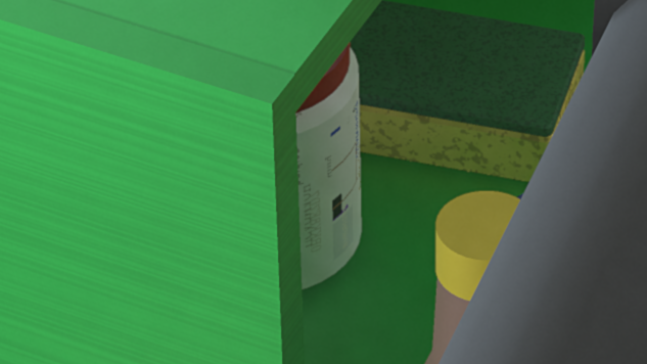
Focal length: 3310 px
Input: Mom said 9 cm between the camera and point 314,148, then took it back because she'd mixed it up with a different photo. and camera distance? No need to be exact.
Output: 121 cm
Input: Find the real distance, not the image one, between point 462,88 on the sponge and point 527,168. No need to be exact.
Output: 4 cm
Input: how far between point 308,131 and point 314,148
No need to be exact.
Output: 1 cm
